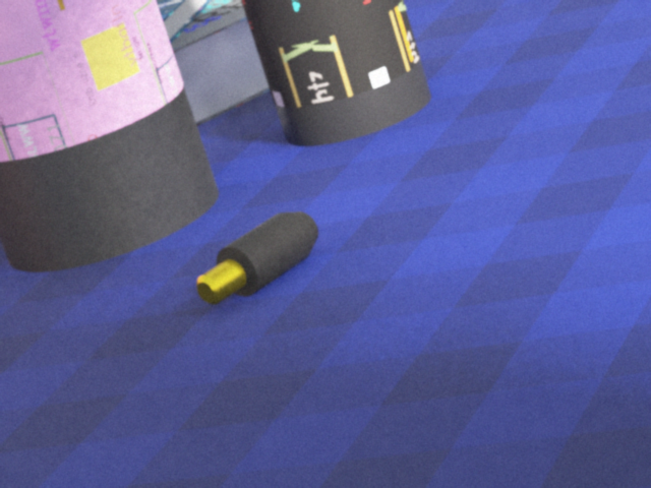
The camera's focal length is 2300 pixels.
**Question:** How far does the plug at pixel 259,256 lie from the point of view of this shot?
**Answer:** Seen from the camera, the plug at pixel 259,256 lies at a depth of 67 cm.

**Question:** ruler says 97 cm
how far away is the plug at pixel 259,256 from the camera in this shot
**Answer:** The distance from the camera to the plug at pixel 259,256 is 97 cm.

